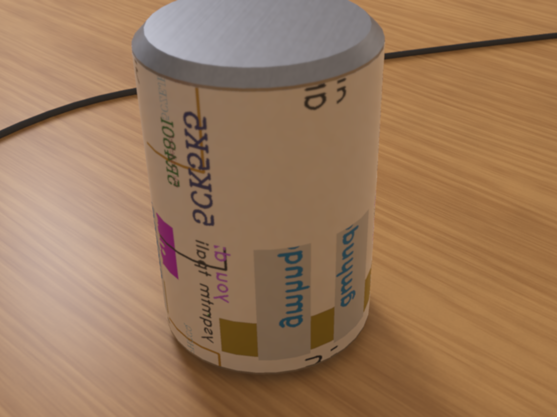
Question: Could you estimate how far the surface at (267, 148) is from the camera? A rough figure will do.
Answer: Looks like 21 centimetres.

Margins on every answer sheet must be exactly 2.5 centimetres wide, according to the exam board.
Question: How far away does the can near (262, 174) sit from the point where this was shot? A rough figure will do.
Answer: Depth: 21 centimetres.

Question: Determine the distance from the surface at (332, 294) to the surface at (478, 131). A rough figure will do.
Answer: The distance is about 19 centimetres.

